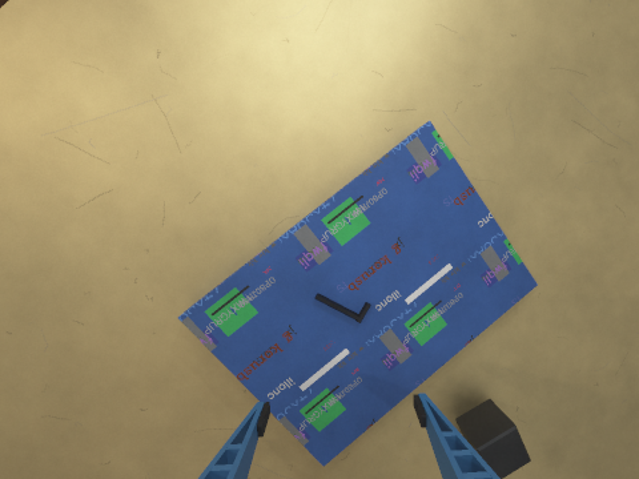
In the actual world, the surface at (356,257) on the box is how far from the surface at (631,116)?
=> about 26.3 centimeters
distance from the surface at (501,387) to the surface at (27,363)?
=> about 35.3 centimeters
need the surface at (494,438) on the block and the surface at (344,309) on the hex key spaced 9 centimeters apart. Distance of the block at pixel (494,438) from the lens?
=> about 21 centimeters
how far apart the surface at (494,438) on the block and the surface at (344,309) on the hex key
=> about 15.2 centimeters
